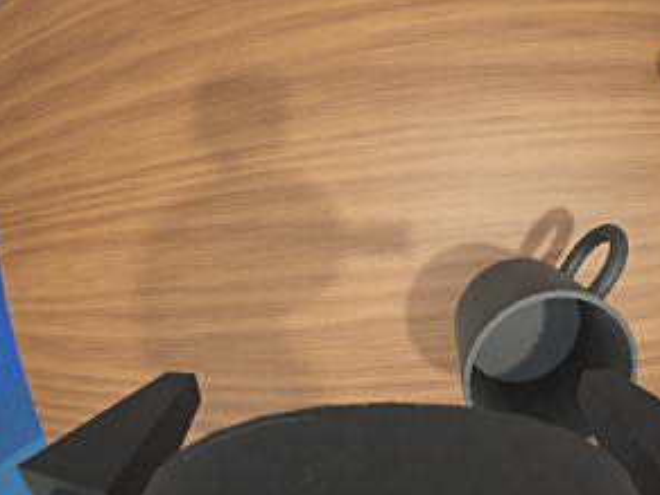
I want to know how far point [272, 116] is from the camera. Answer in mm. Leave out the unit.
289
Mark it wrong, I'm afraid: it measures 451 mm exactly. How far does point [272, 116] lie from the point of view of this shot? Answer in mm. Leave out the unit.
451
